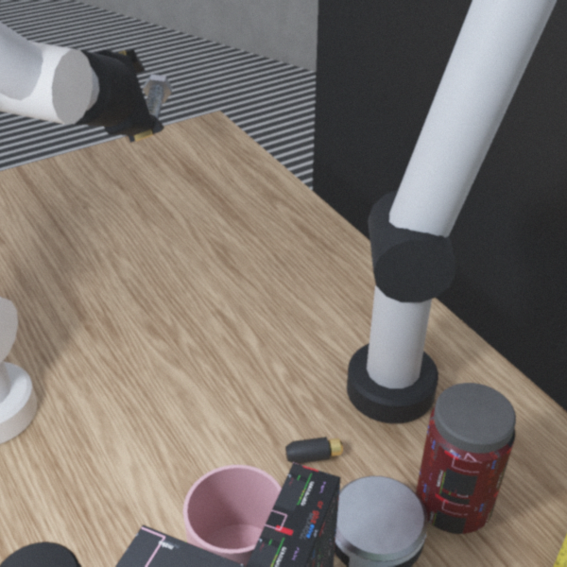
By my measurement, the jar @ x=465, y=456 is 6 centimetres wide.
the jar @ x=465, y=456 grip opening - 6 centimetres
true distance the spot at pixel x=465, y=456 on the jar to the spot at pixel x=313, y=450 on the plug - 15 centimetres
